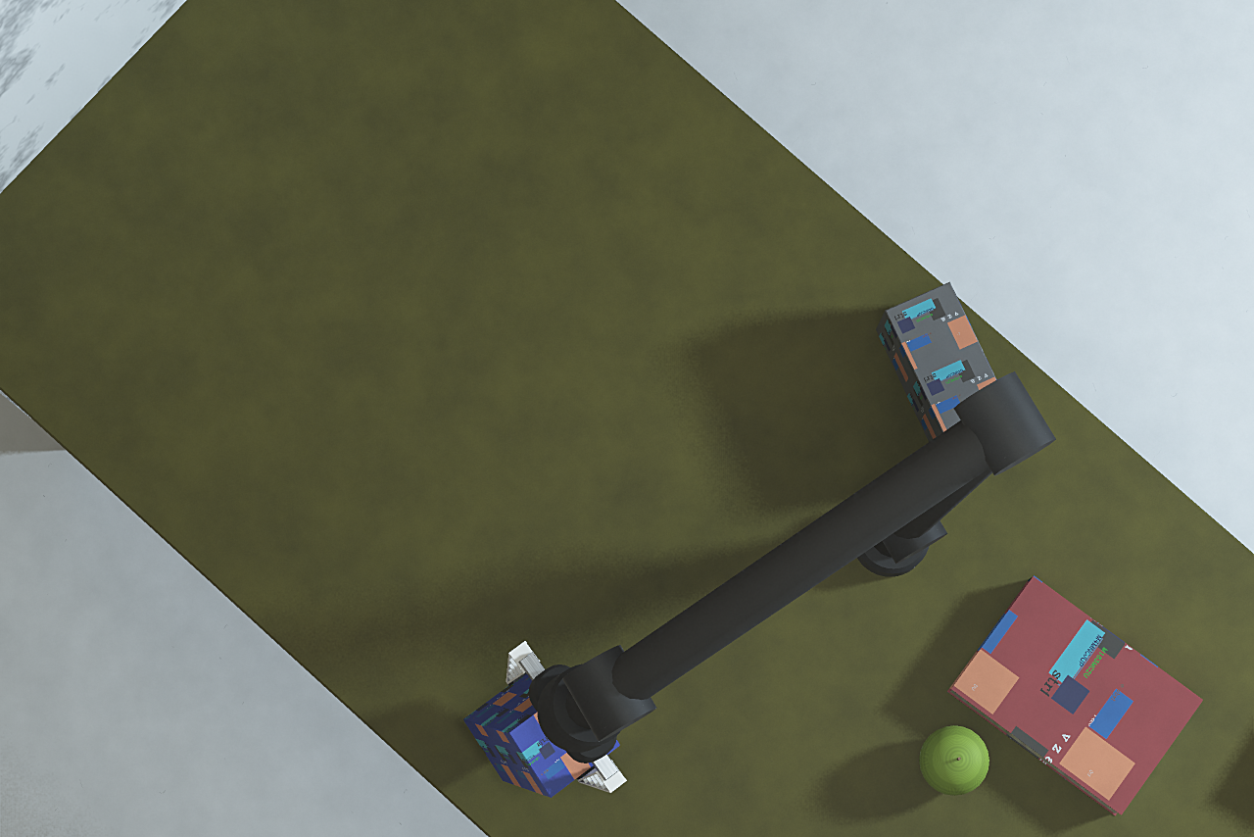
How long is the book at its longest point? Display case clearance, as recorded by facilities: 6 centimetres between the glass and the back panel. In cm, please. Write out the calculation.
Depth: about 249.7 cm
Opposite edges: (990, 633), (1160, 759)
Size in the image = sqrt((1160 - 990)^2 + (759 - 633)^2) = 212 px
Focal length: about 2780 px
True size = depth * size in the image / focal length = 249.7 * 212 / 2780 = 19.0 cm
